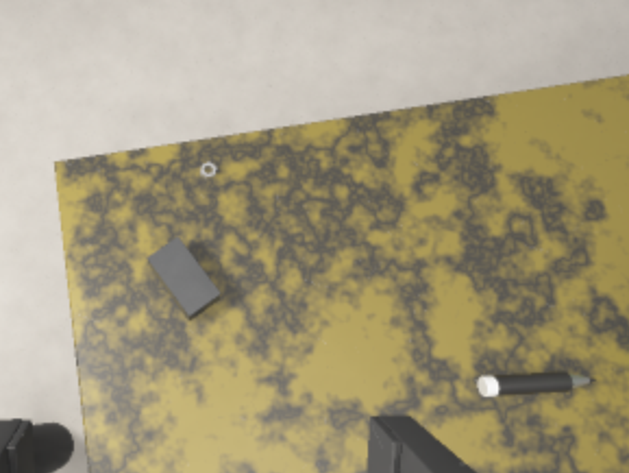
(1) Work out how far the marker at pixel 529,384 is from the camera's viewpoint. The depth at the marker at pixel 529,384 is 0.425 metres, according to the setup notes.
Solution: 0.425 metres.
